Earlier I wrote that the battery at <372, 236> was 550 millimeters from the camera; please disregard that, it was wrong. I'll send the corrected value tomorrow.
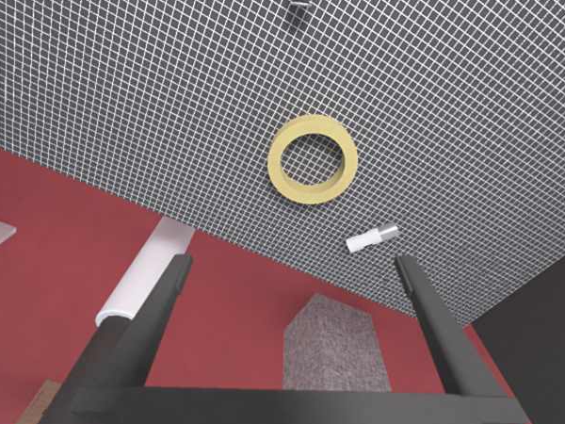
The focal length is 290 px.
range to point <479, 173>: 365 millimeters
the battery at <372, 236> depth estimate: 398 millimeters
